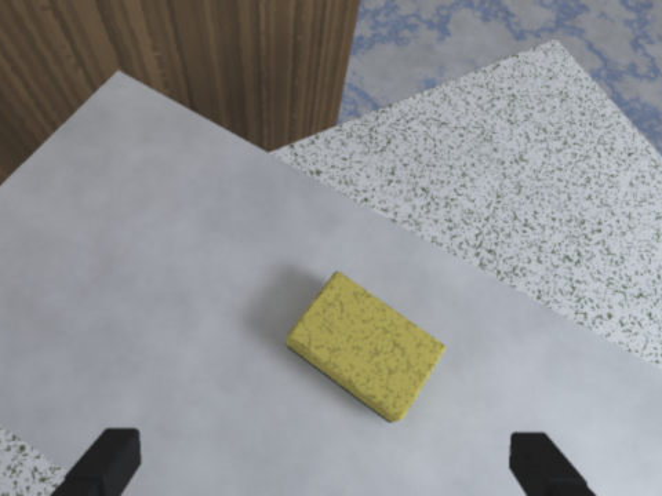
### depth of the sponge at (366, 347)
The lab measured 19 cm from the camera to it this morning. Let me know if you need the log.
19 cm

